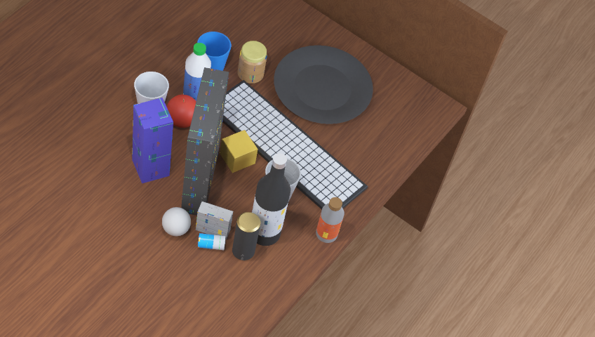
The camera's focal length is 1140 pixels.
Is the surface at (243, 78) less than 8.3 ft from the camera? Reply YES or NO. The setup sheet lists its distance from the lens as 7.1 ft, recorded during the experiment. YES
